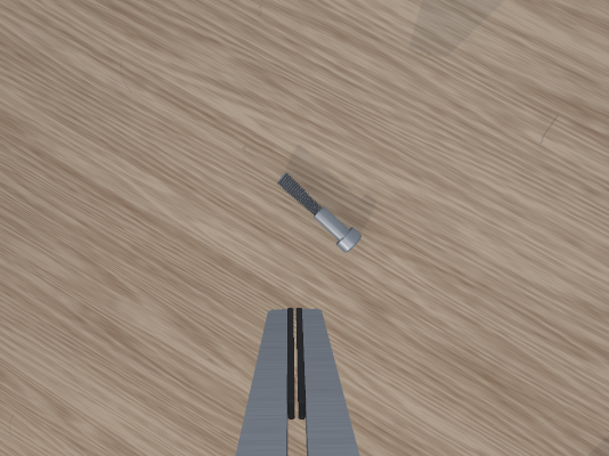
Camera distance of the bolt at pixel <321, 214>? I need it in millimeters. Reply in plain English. In camera coordinates, the bolt at pixel <321, 214> has a depth of 171 millimetres.
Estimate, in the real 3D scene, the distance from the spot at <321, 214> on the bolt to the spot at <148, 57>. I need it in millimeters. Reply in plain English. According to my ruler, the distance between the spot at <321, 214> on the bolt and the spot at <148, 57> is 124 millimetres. The straight-line distance between the spot at <321, 214> on the bolt and the spot at <148, 57> is 124 millimetres.
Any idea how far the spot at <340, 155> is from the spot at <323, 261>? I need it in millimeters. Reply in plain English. The vector from the spot at <340, 155> to the spot at <323, 261> has a length of 56 millimetres.
